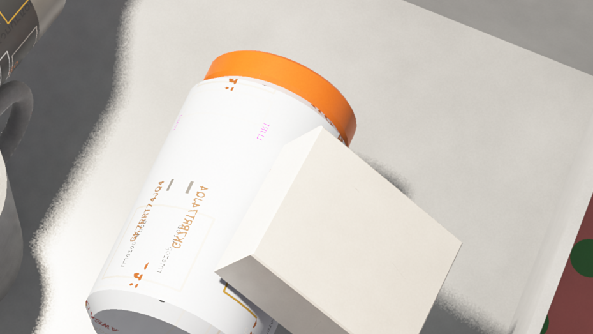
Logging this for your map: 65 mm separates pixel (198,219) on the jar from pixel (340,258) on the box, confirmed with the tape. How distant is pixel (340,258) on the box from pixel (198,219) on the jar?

65 mm

